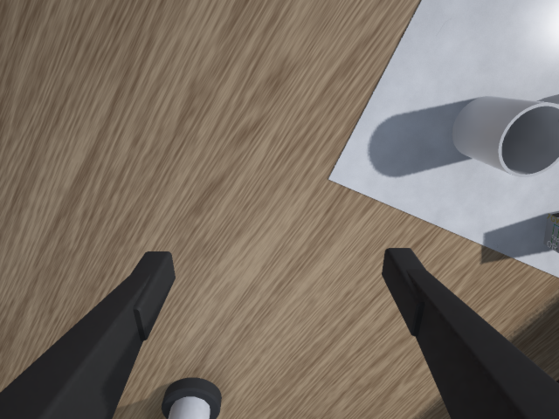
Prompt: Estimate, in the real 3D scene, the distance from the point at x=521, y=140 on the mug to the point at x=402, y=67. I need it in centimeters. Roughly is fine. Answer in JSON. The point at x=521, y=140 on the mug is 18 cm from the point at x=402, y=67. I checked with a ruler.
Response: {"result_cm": 18}

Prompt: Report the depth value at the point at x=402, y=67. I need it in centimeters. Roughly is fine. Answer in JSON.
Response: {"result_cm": 41}

